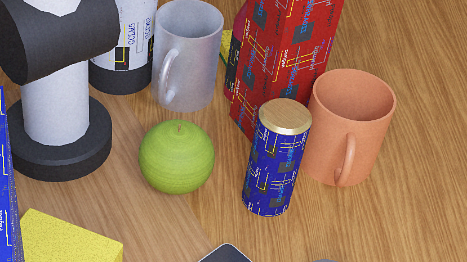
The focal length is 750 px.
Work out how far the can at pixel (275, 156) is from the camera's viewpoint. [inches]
roughly 29.6 inches
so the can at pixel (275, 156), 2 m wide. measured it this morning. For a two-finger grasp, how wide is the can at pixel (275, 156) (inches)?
It looks closer to 2 inches, so I'd double-check that 2 m.
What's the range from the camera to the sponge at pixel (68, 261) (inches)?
roughly 28.8 inches
